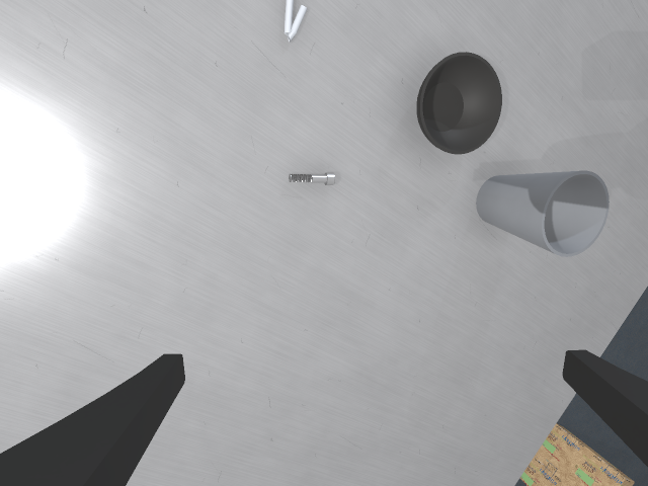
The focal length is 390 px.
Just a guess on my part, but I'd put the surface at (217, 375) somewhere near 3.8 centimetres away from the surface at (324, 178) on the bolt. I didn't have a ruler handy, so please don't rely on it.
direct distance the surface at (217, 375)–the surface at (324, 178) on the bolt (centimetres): 22.7
